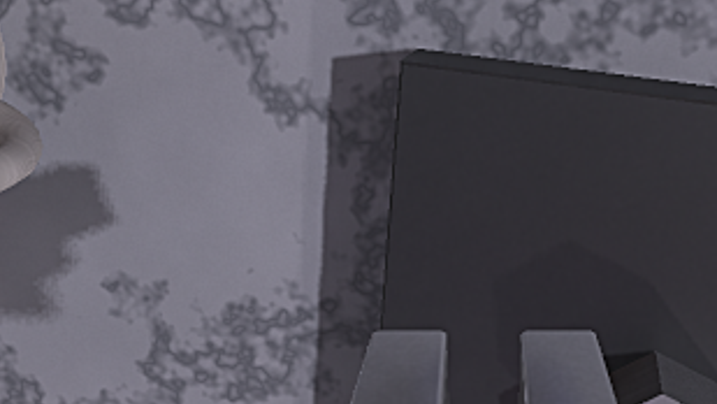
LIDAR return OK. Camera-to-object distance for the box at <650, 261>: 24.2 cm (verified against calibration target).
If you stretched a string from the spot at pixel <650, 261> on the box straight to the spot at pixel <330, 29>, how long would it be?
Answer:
From the spot at pixel <650, 261> on the box to the spot at pixel <330, 29> it is 13.2 cm.
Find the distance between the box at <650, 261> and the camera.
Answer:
The box at <650, 261> sits 24.2 cm from the camera.
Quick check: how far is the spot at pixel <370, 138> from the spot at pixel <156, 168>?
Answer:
Between the spot at pixel <370, 138> and the spot at pixel <156, 168>, the distance is 8.3 cm.
